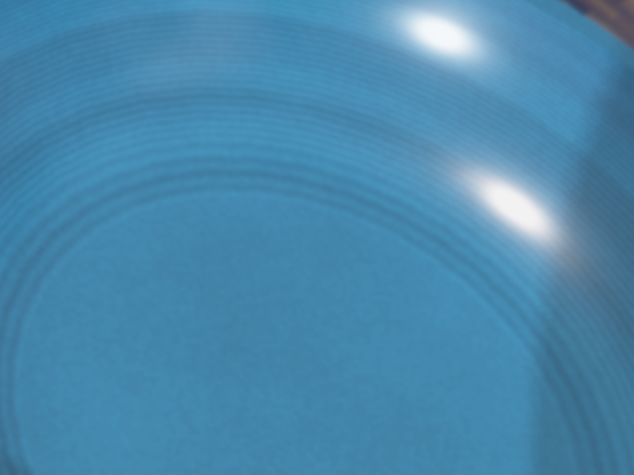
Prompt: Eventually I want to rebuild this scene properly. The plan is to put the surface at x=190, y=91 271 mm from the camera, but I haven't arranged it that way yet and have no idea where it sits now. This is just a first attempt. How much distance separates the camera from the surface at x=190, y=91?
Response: 218 mm

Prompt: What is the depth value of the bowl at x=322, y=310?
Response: 211 mm

